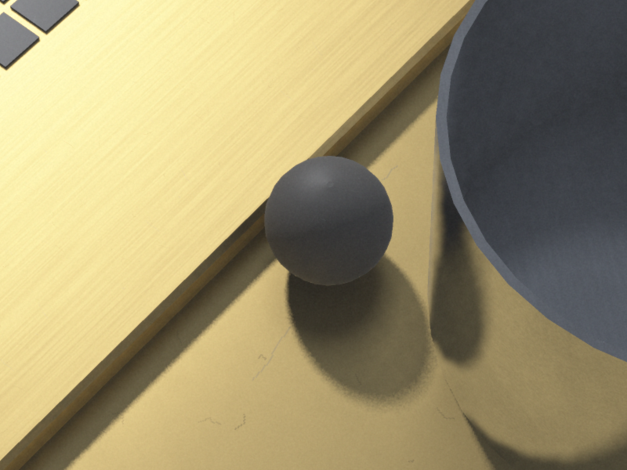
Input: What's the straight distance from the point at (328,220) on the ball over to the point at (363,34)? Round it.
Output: 9 cm
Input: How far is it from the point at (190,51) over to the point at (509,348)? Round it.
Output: Approximately 18 cm.
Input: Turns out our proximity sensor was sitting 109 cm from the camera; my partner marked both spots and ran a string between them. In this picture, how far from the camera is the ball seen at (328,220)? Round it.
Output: Somewhere near 76 cm.
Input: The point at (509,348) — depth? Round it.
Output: 71 cm from the camera.
